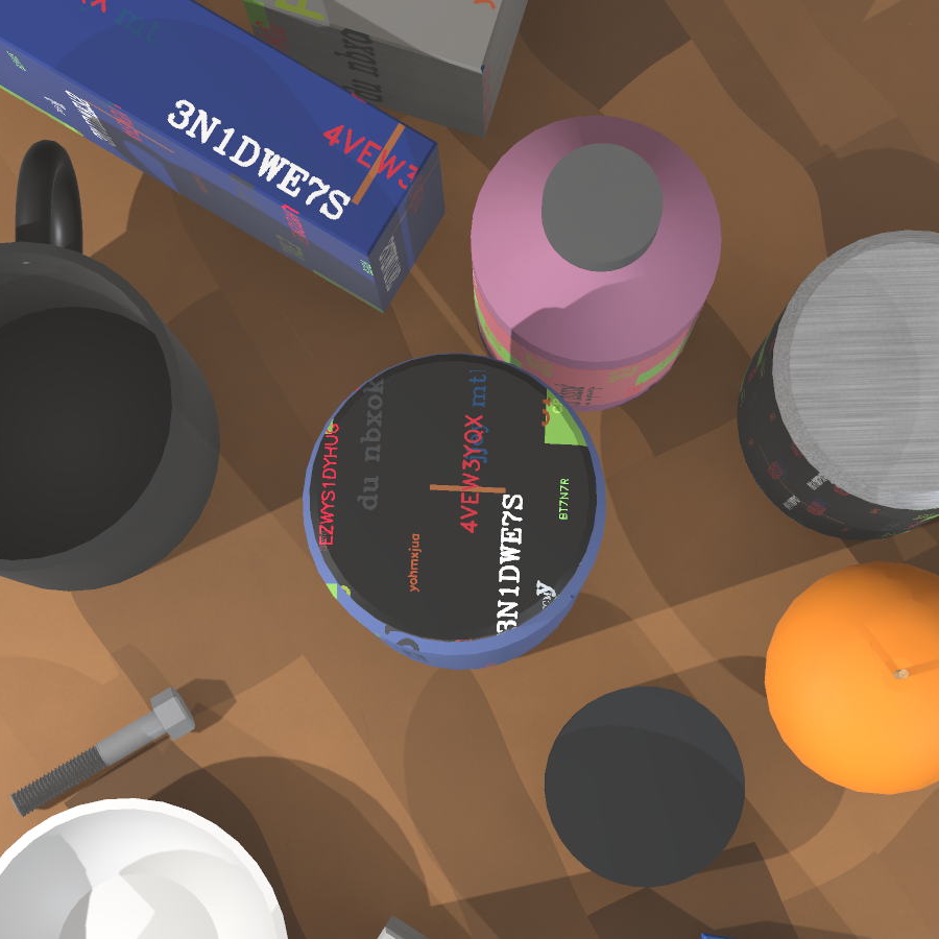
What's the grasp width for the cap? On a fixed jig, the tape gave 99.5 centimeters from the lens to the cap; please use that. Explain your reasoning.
Depth = 99.5 cm, as given
Opposite edges: (545, 787), (744, 787)
Size in the image = 744 - 545 = 199 px
Focal length ≈ 2560 px
Actual size = depth · size in the image / focal length = 99.5 · 199 / 2560 = 7.7 cm
